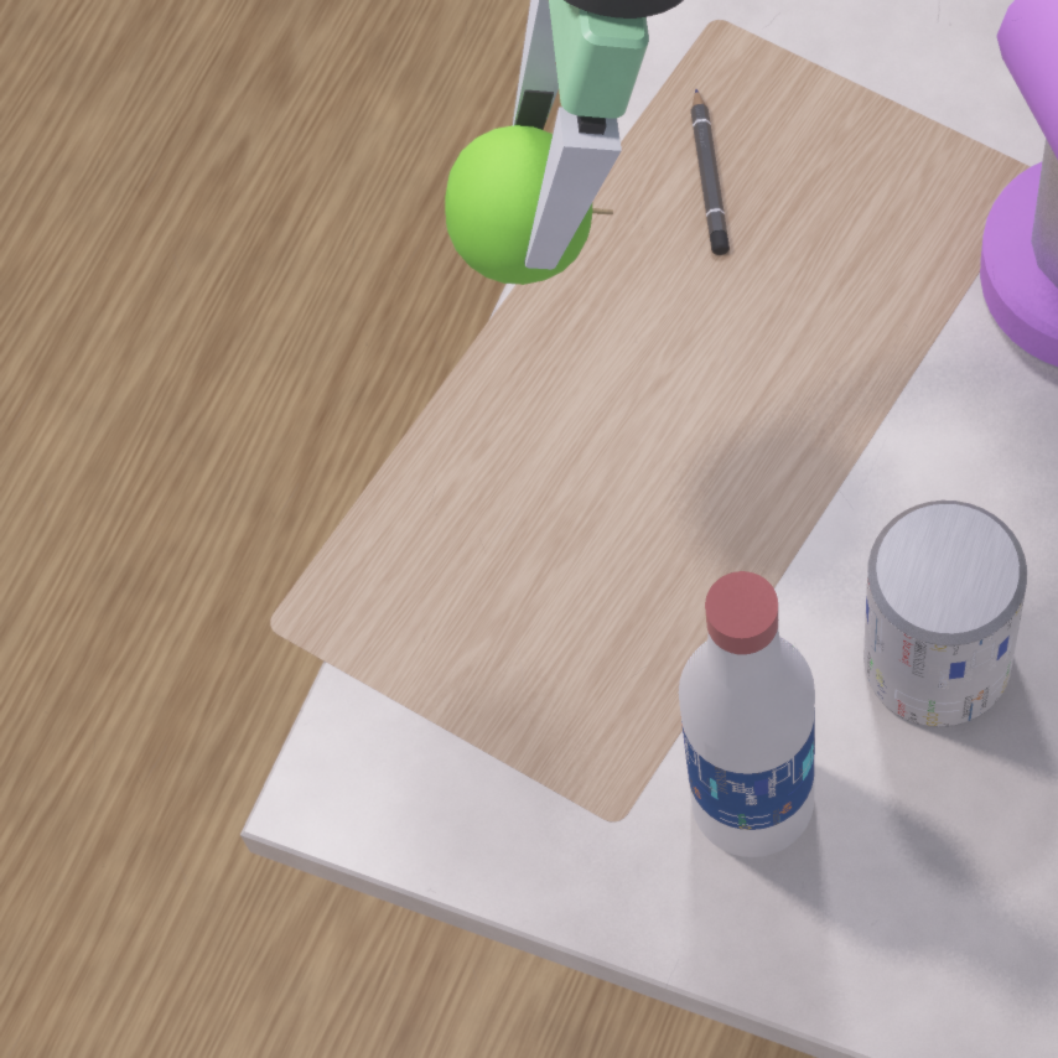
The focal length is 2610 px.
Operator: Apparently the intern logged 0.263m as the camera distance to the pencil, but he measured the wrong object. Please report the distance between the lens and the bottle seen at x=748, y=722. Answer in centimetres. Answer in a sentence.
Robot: The distance between the lens and the bottle seen at x=748, y=722 is 111.8cm.
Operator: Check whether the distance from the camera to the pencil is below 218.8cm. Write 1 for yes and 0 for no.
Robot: 1
